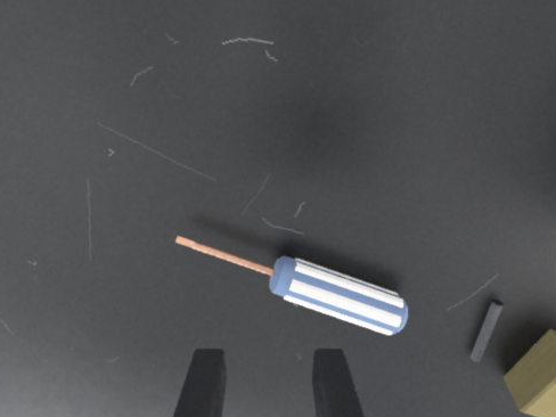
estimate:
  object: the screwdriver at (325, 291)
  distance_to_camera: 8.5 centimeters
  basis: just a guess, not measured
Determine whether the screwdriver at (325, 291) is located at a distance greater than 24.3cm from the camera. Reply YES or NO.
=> NO
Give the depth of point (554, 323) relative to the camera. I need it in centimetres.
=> The camera sees point (554, 323) at a depth of 21.5cm.
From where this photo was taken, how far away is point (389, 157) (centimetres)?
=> Measured from the camera, point (389, 157) is 17.8cm away.
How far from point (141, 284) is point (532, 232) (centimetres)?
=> Between point (532, 232) and point (141, 284), the distance is 22.9cm.
